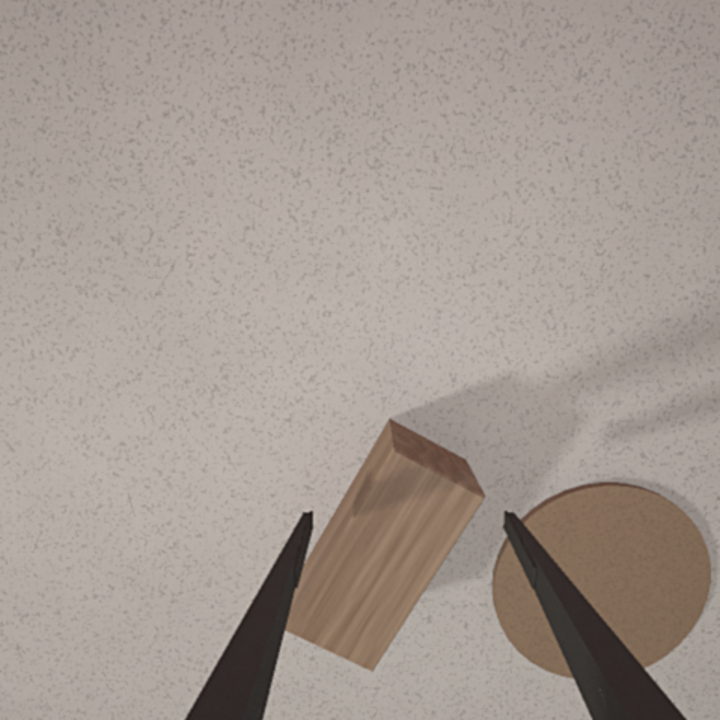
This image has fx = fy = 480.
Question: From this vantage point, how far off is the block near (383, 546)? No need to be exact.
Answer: About 17 centimetres

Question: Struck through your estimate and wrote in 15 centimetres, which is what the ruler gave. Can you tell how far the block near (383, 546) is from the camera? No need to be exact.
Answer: 15 centimetres

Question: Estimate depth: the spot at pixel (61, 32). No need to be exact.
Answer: About 16 centimetres

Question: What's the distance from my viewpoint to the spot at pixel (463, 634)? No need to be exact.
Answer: About 19 centimetres

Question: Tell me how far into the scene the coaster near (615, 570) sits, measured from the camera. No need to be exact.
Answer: About 18 centimetres

